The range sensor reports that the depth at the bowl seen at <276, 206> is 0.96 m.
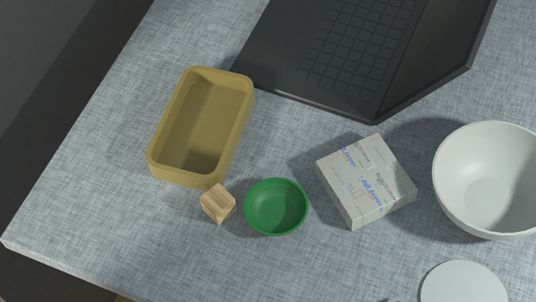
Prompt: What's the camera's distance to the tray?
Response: roughly 1.029 m

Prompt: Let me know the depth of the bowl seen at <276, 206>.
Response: 0.96 m

